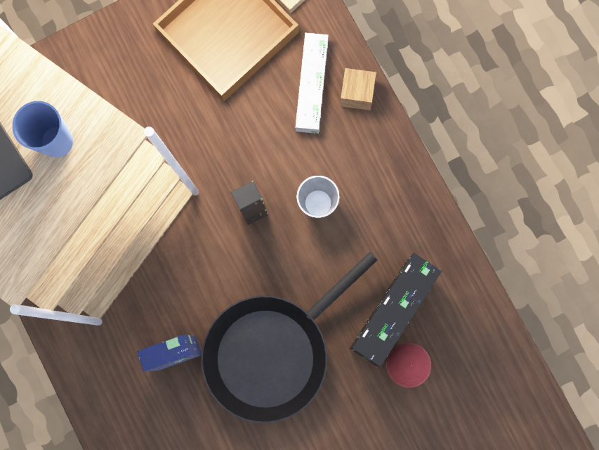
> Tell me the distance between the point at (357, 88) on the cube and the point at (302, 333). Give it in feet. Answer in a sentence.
The direct distance between the point at (357, 88) on the cube and the point at (302, 333) works out to 1.6 feet.
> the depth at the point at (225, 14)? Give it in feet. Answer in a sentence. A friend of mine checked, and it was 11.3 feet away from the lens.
The camera sees the point at (225, 14) at a depth of 11.3 feet.
